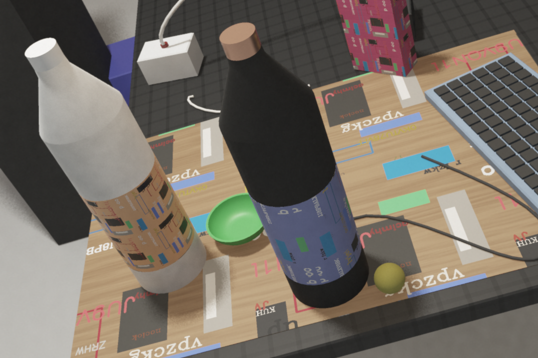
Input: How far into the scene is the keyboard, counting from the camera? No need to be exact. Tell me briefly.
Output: Roughly 82 cm.
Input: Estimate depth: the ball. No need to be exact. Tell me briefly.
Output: Around 71 cm.
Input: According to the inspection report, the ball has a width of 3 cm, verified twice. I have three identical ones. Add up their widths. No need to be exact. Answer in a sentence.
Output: It works out to 9 cm.
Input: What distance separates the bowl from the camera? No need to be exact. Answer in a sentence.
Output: That's 85 cm.
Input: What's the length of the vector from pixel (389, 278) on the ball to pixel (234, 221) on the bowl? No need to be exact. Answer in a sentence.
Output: I get 23 cm.
